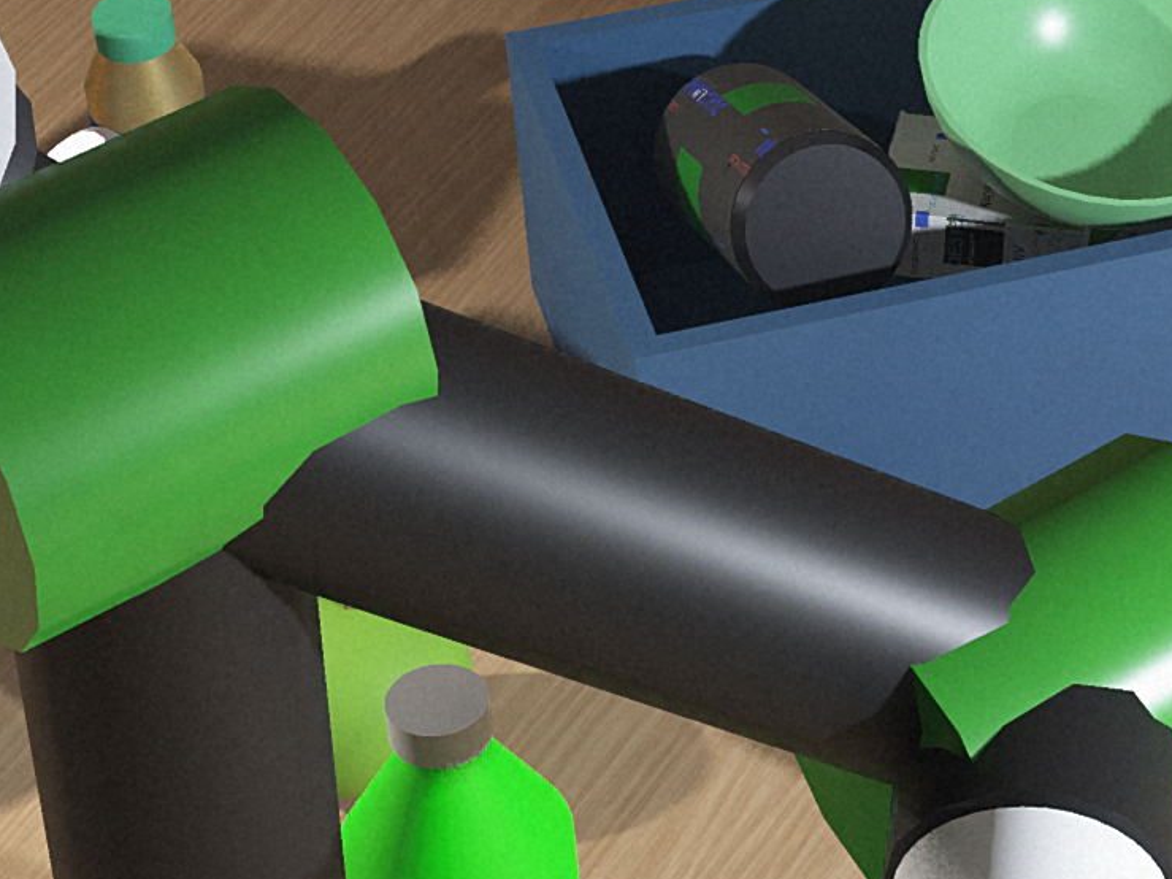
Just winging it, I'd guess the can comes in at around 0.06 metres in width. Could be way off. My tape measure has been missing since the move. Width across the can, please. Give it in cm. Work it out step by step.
Depth: about 152.7 cm
Endpoints: (717, 251), (846, 122)
Apparent size = sqrt((846 - 717)^2 + (251 - 122)^2) = 182 px
Focal length: about 4380 px
Physical size = depth * apparent size / focal length = 152.7 * 182 / 4380 = 6.3 cm
